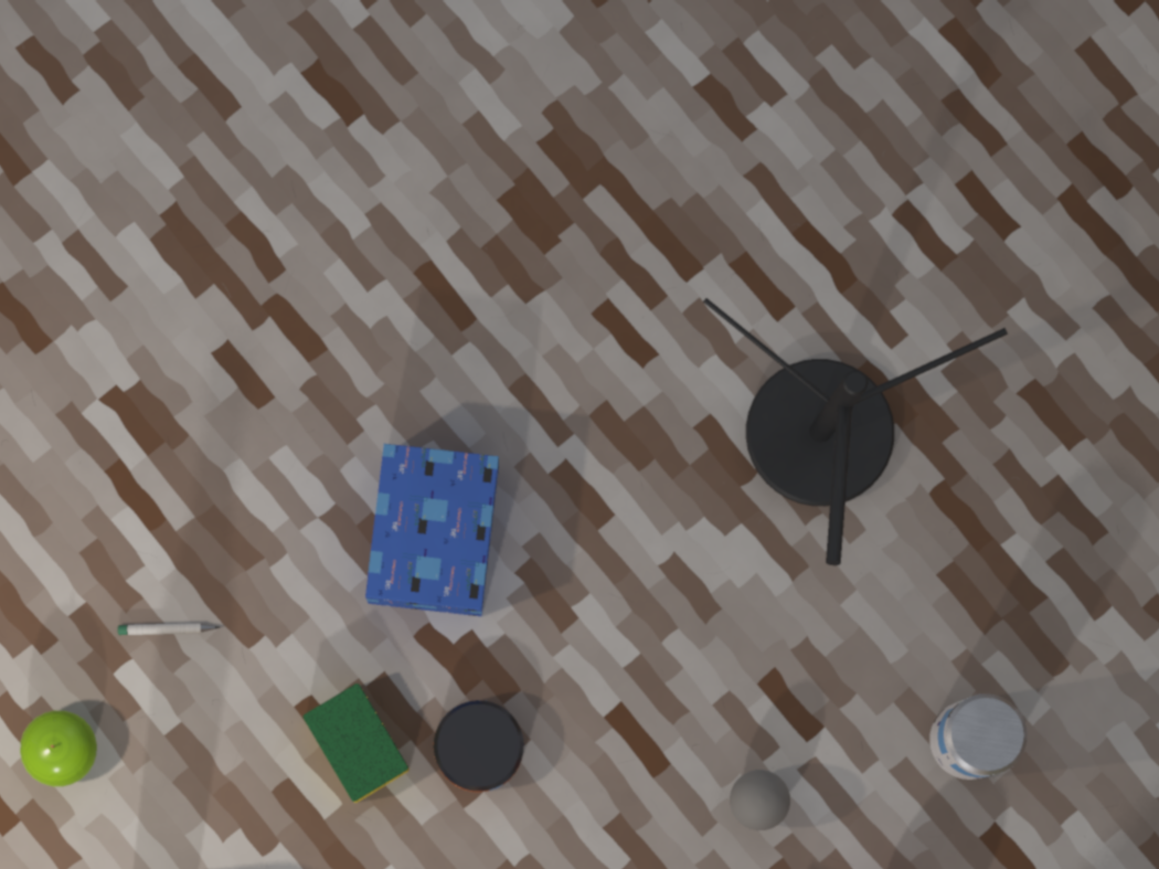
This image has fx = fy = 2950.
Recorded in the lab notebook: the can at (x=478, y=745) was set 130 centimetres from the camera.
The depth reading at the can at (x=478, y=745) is 130 centimetres.
